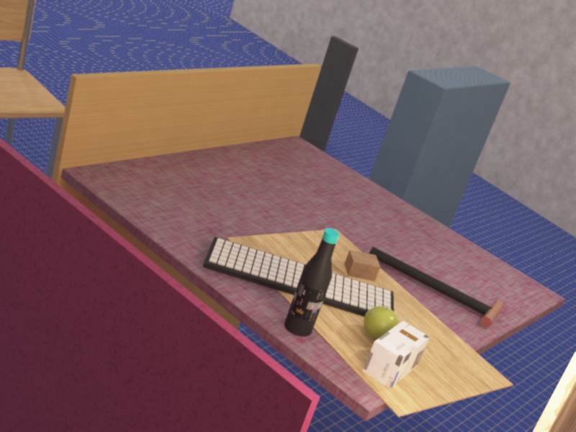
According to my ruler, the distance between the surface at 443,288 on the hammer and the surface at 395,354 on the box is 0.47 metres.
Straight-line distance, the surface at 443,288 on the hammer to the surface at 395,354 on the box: 0.47 metres.
